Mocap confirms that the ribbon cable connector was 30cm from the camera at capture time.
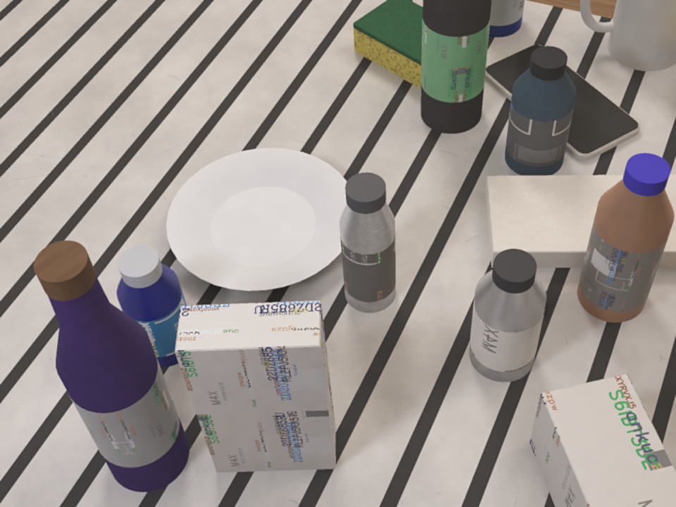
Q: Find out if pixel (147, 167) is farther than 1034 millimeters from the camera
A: No
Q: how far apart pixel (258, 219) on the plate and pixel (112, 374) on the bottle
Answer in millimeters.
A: 296 millimeters
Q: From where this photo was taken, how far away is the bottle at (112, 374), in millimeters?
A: 557 millimeters
